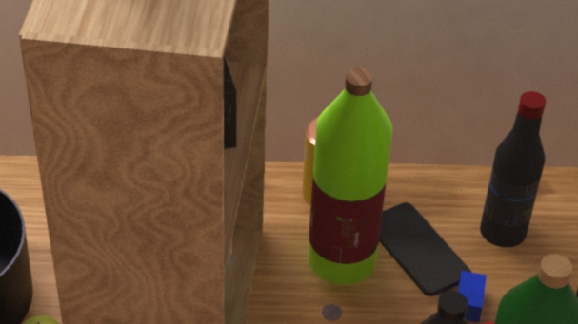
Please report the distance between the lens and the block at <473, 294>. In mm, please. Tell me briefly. 1620 mm, roughly.
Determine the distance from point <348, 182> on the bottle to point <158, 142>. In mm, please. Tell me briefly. Around 423 mm, point to point.
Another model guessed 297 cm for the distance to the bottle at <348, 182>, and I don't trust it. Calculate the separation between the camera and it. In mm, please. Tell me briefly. The bottle at <348, 182> sits about 1531 mm away.
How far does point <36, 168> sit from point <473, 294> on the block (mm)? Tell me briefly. Somewhere around 617 mm.
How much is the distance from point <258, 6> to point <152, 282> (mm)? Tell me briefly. Close to 346 mm.
